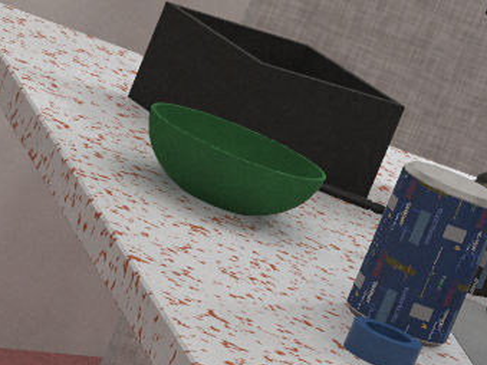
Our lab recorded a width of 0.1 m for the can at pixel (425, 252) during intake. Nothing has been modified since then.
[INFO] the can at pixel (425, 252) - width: 0.1 m
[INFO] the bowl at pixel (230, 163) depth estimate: 3.65 m
